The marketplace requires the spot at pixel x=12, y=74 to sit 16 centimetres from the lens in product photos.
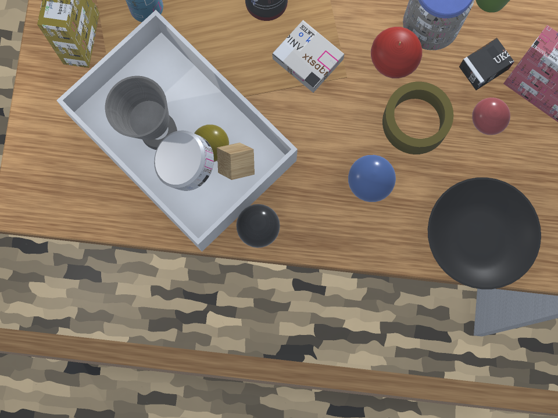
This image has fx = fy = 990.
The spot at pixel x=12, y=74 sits 249 centimetres from the camera.
